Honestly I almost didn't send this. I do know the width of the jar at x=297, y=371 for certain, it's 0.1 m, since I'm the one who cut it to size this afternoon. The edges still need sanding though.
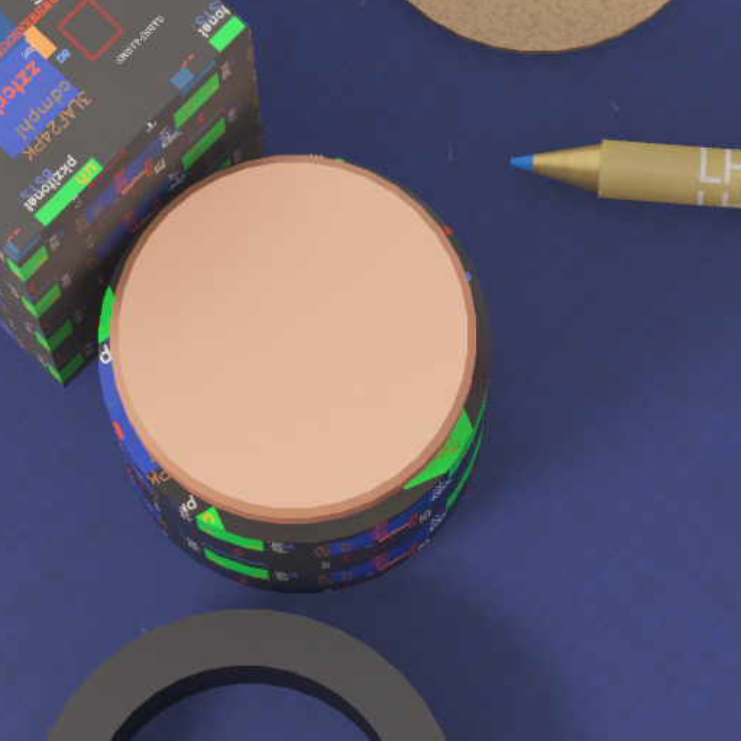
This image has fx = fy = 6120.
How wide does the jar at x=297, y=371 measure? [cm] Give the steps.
Physical size = 10.0 cm (as stated)
So the width is 10.0 cm.
